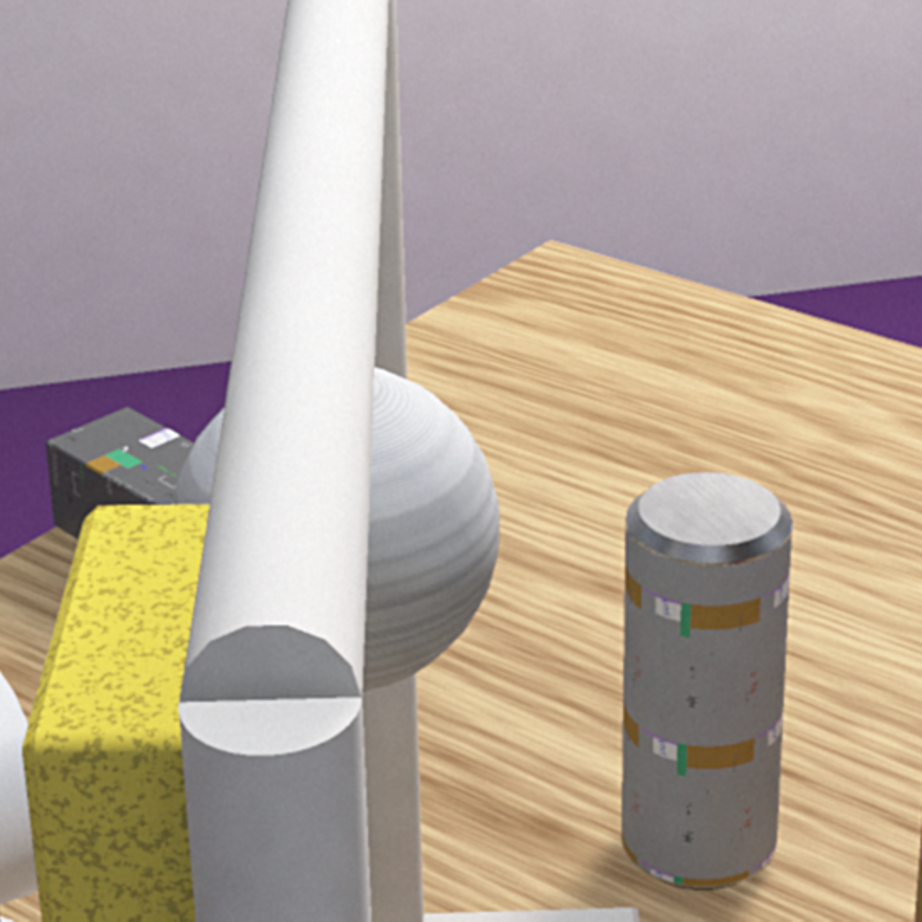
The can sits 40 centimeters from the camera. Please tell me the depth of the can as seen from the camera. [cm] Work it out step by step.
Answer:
Depth: about 40.0 cm (as stated)
There's nothing to calculate: the depth is 40.0 cm.
